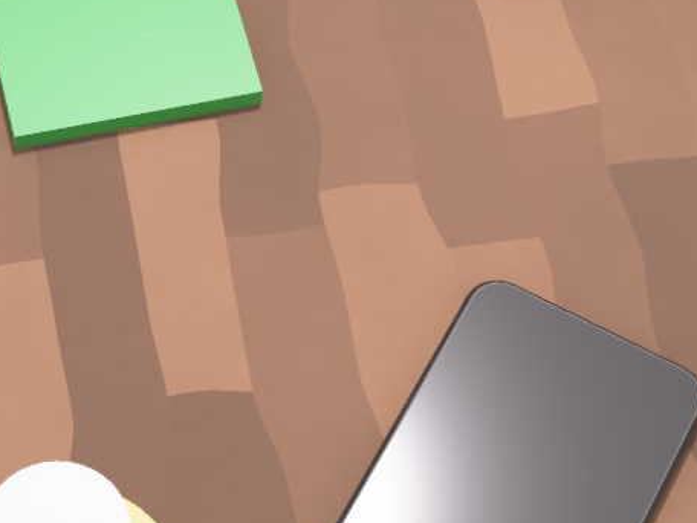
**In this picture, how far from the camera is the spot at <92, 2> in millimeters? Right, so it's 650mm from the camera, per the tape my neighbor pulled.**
It's 650mm away.

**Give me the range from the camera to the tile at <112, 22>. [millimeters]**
That's 647mm.

